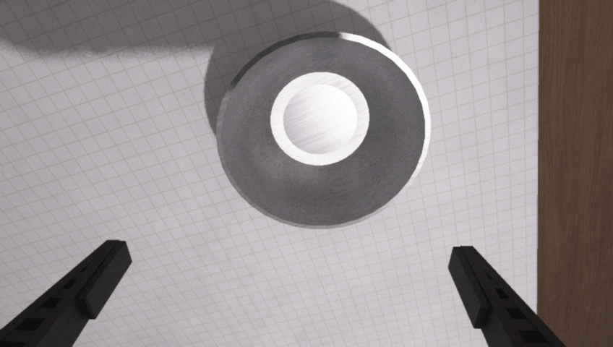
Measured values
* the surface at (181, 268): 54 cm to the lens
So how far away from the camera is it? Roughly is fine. 54 cm
